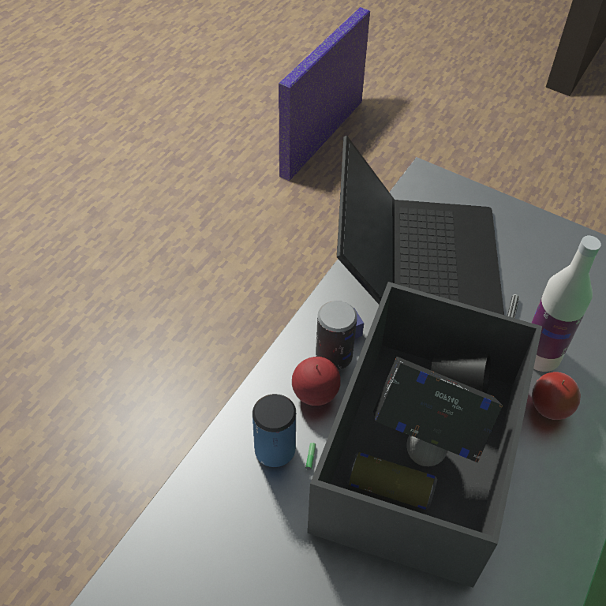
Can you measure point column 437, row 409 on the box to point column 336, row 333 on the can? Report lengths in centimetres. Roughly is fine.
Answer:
23 cm
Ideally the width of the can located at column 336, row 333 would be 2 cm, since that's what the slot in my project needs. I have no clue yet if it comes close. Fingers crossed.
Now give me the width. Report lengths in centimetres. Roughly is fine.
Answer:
6 cm
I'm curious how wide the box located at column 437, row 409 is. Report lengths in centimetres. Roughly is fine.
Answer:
10 cm
